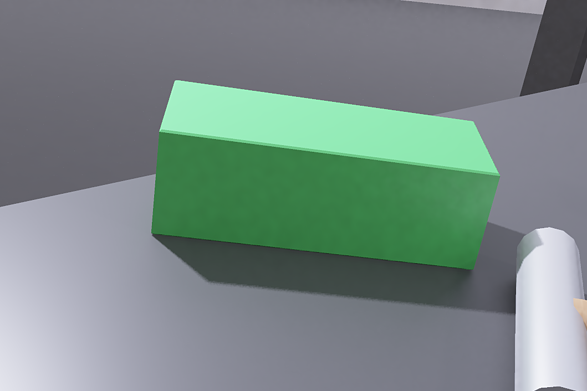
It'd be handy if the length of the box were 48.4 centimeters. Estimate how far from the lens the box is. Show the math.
True size ≈ 13.9 cm
Edge pixels: (157, 156), (494, 194)
Size in pixels = √((494 - 157)² + (194 - 156)²) = 339 px
Focal length ≈ 860 px
Depth = focal length · true size / size in pixels = 860 · 13.9 / 339 = 35.3 cm
